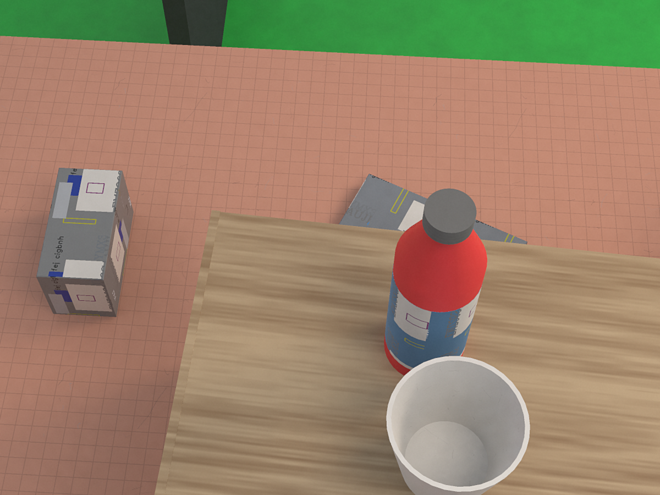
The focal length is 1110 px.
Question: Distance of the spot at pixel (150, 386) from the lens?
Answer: About 1.053 m

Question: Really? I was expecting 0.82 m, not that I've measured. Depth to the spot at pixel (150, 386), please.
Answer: About 1.053 m

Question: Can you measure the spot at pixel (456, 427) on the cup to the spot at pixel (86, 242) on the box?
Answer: About 0.444 m

